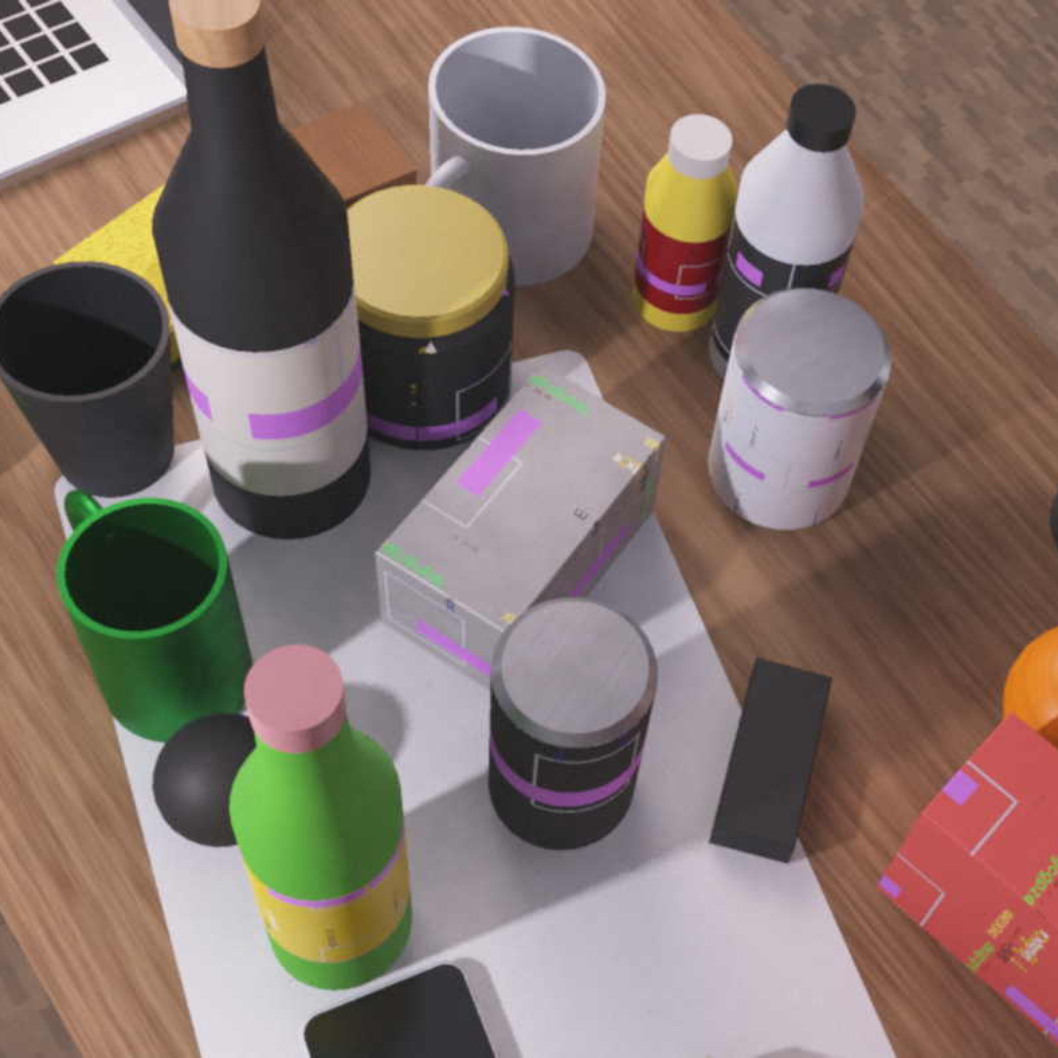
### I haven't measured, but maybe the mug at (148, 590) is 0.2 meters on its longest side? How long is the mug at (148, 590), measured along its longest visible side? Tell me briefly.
Approximately 0.101 meters.

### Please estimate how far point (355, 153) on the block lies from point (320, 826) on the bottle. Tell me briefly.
Roughly 0.461 meters in a straight line.

